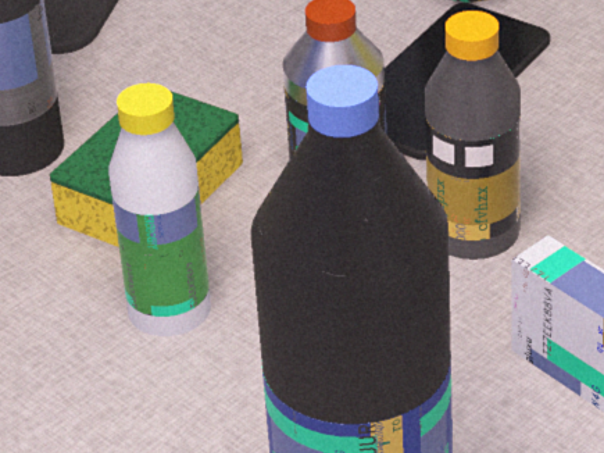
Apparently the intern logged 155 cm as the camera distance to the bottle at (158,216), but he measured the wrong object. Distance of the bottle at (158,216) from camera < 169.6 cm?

yes

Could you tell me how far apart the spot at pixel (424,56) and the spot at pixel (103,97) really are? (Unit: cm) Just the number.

21.3

